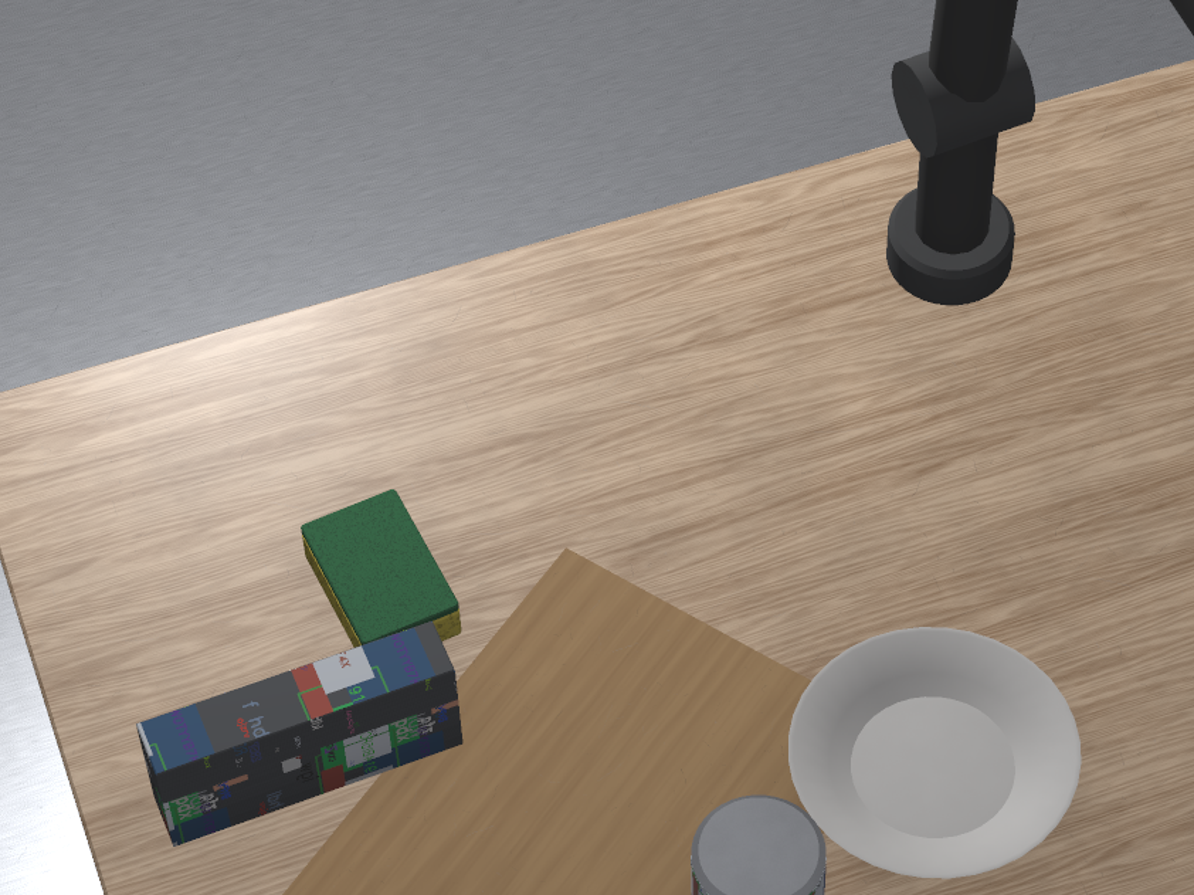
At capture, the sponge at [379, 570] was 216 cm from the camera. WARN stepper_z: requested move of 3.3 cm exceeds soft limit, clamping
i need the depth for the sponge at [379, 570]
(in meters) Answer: 2.16 m
